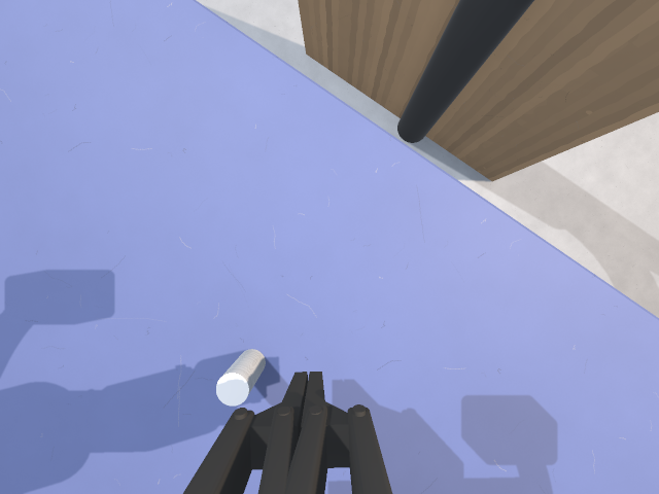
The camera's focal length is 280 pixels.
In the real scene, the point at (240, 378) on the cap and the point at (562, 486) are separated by 19.5 cm, point to point.
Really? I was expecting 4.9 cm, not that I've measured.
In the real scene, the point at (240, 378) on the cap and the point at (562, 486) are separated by 19.5 cm, point to point.
